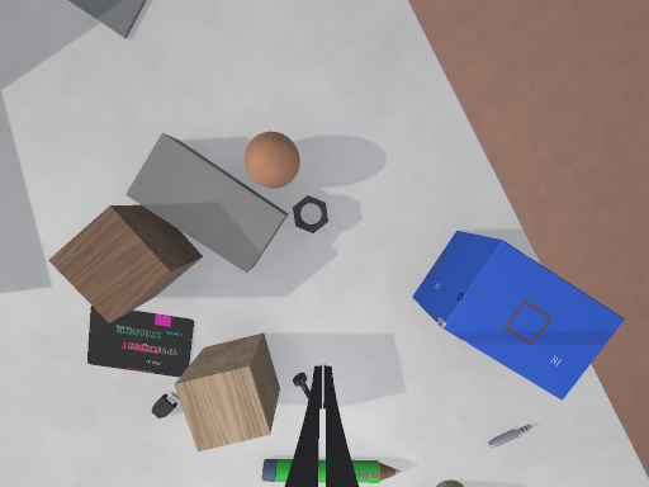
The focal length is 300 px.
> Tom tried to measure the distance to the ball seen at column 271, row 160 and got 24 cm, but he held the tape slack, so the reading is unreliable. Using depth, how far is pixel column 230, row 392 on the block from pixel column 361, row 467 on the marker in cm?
Approx. 14.6 cm.
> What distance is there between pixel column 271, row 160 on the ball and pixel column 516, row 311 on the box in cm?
Approx. 18.5 cm.
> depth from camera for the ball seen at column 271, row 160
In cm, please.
Approx. 20 cm.
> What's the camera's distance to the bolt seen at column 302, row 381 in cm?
Approx. 25.2 cm.
